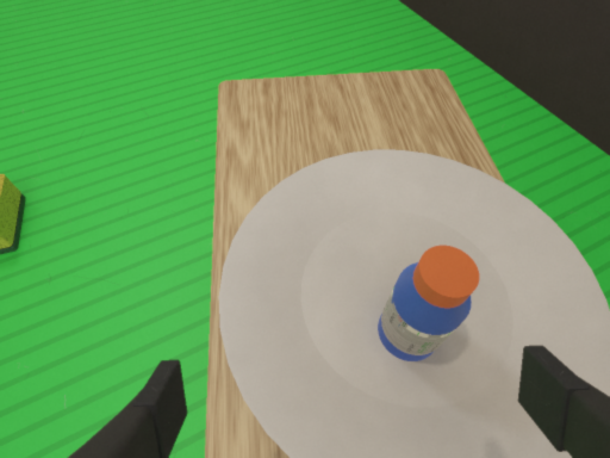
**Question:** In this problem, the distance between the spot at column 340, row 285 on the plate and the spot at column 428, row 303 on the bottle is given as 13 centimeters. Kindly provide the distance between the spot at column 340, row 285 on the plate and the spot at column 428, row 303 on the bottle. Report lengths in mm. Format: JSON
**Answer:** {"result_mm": 130}

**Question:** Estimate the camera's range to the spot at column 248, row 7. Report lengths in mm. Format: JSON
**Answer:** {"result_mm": 726}

